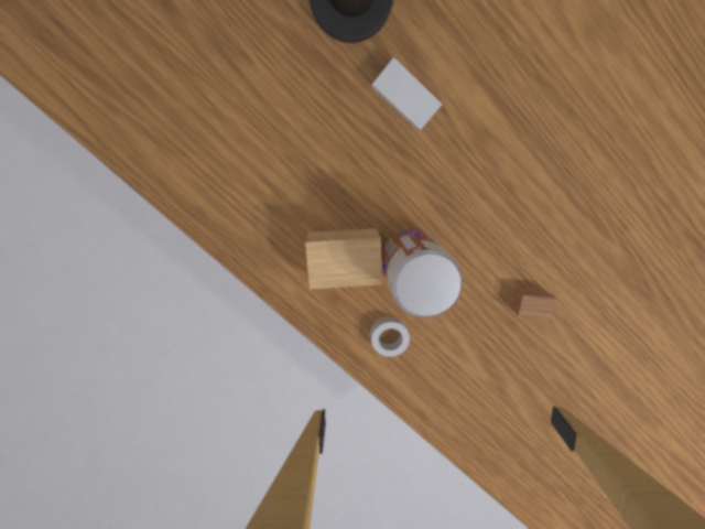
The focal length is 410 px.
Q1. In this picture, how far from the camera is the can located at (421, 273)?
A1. About 0.41 m

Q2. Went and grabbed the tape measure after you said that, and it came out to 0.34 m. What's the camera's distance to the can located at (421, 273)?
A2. 0.34 m

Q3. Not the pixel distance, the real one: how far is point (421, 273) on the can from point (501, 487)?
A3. About 0.359 m

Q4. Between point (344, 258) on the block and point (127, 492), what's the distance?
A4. About 1.41 m

